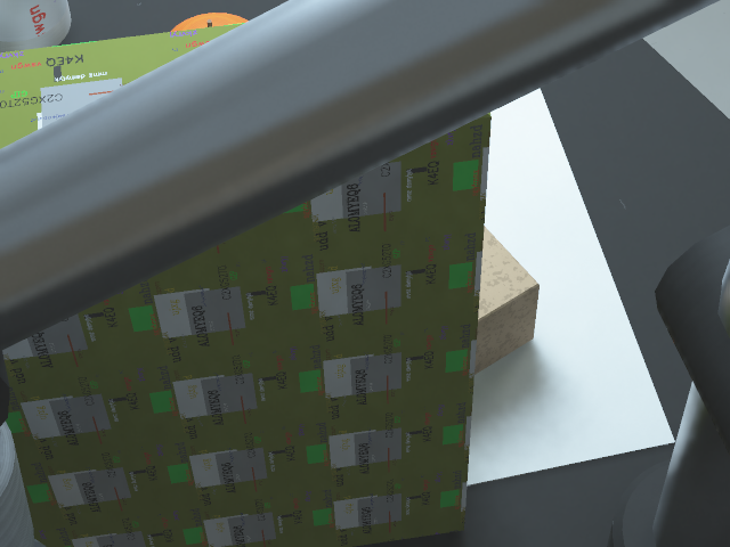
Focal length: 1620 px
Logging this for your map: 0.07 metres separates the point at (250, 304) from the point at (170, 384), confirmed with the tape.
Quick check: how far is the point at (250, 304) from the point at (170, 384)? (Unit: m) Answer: 0.07
